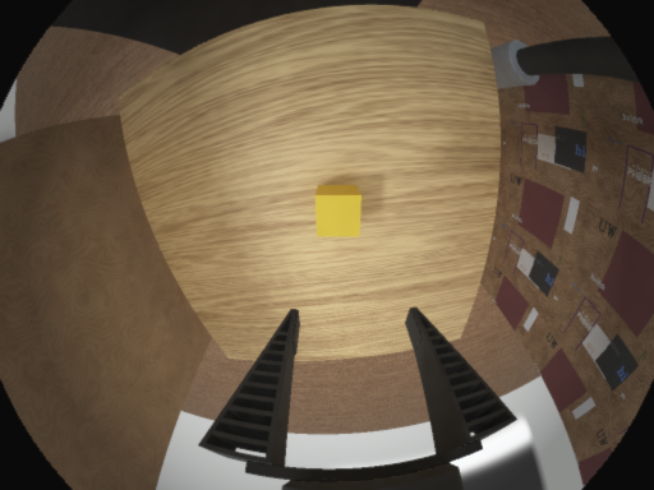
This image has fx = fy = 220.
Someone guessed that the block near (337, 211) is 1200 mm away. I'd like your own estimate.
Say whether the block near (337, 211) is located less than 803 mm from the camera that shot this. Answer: yes
